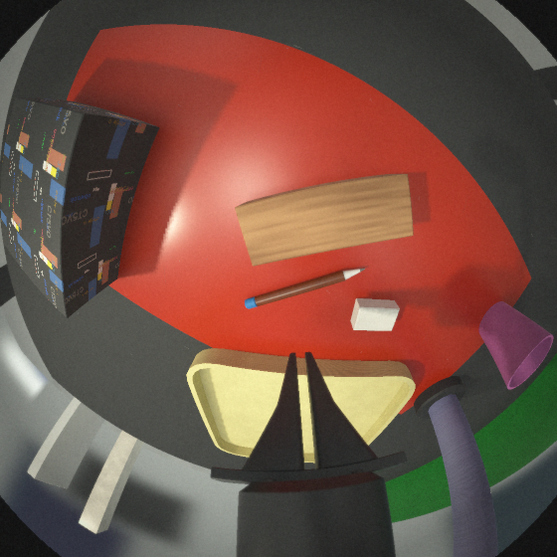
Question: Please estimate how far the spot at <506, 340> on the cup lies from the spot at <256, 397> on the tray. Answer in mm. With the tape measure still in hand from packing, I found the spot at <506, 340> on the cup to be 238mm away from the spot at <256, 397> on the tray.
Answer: 238mm.

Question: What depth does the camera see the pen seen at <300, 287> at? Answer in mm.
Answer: About 135mm.

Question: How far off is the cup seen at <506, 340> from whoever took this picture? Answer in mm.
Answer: About 102mm.

